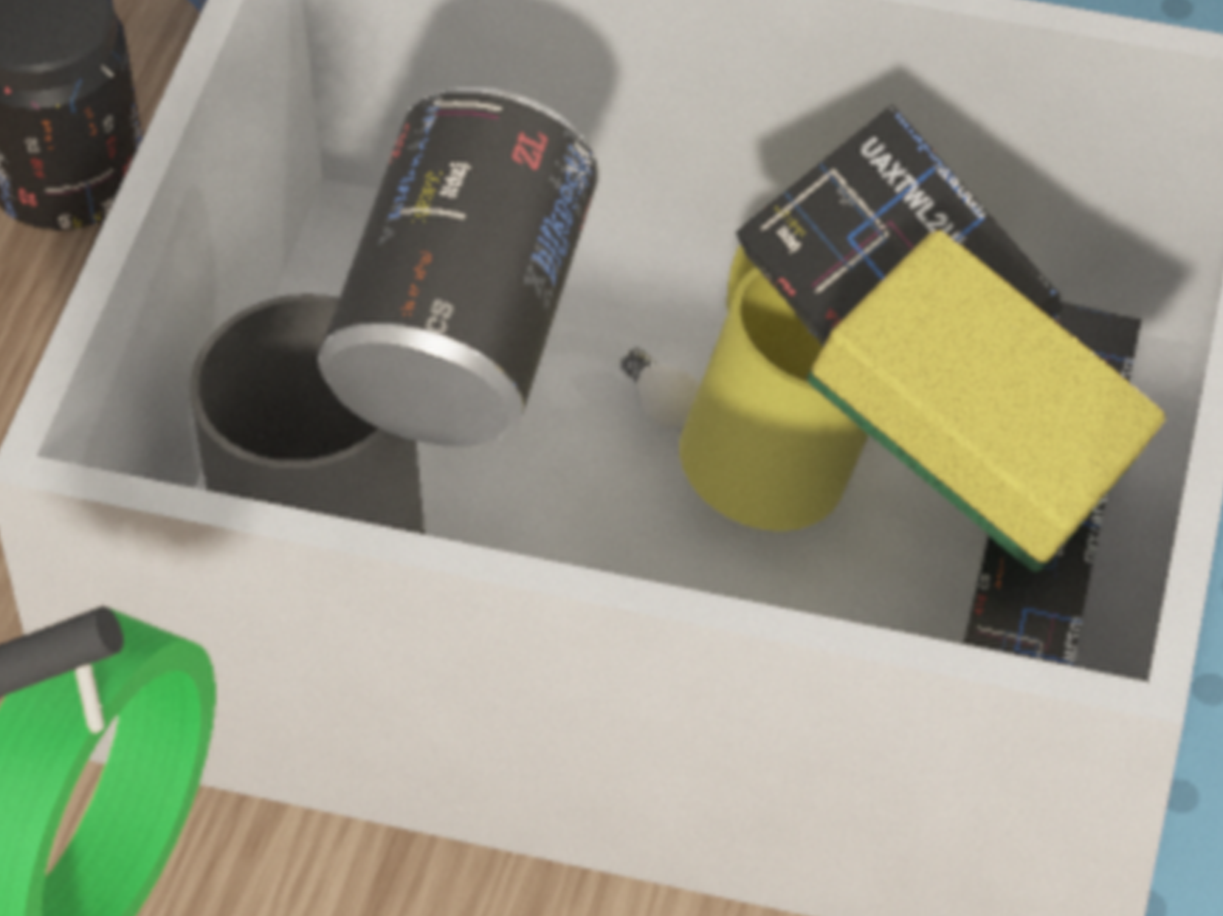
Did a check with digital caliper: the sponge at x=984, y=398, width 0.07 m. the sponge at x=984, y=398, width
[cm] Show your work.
Physical span = 7.0 cm (as stated)
No estimate is needed, so the answer is 7.0 cm.
